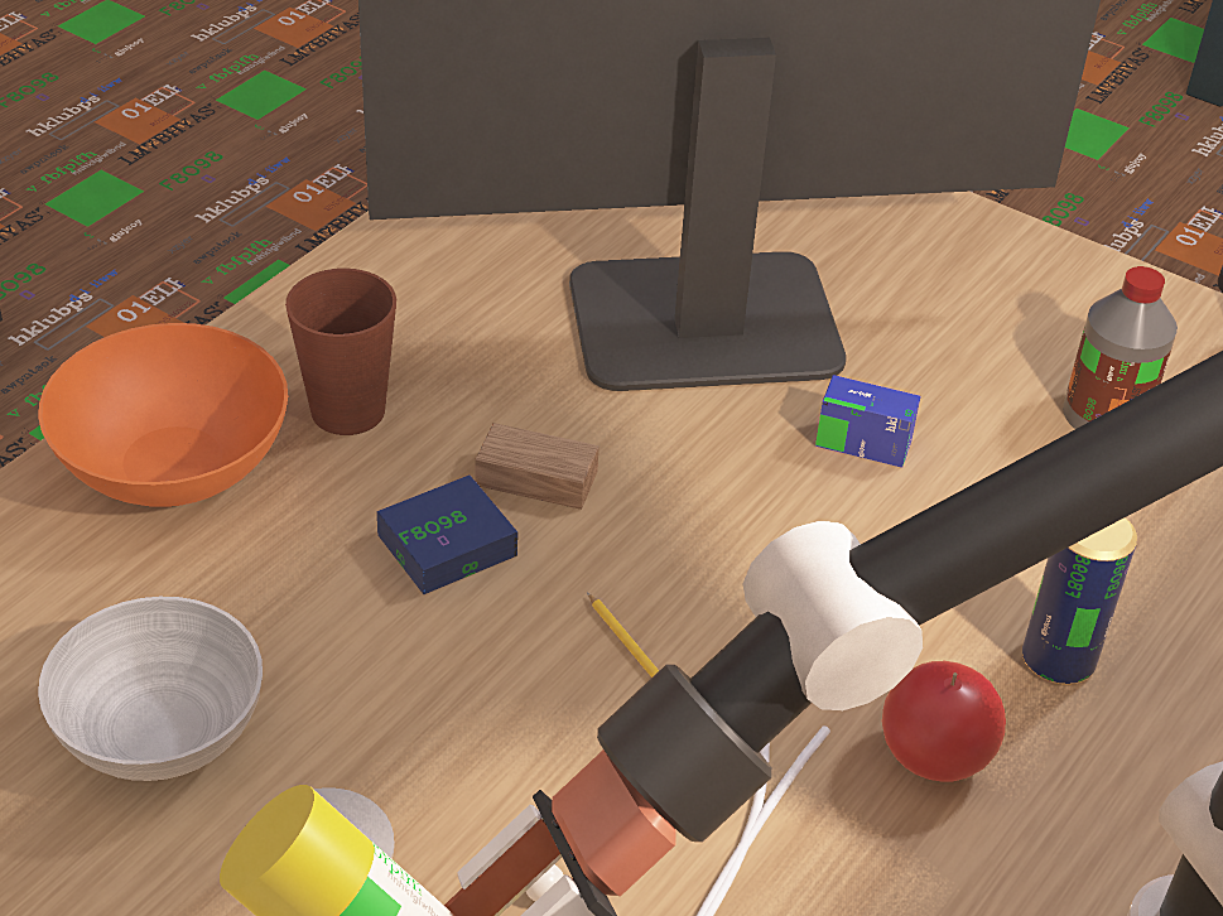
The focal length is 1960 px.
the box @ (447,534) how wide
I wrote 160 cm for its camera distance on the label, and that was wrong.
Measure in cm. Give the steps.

Distance ≈ 146.3 cm
Opposite edges: (394, 555), (500, 511)
Size in the image = √((500 − 394)² + (555 − 511)²) = 115 px
Physical size = distance × size in the image ÷ focal length = 146.3 × 115 ÷ 1960 = 8.6 cm
